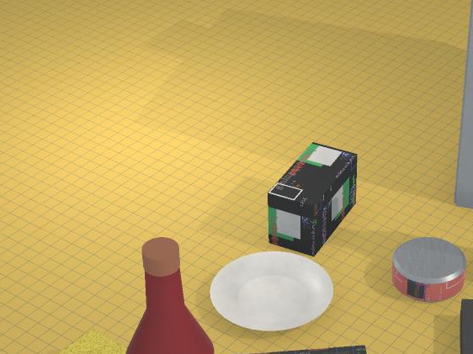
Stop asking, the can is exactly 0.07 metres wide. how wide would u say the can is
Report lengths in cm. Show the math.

Actual size = 7.0 cm (your figure)
So the width is 7.0 cm.
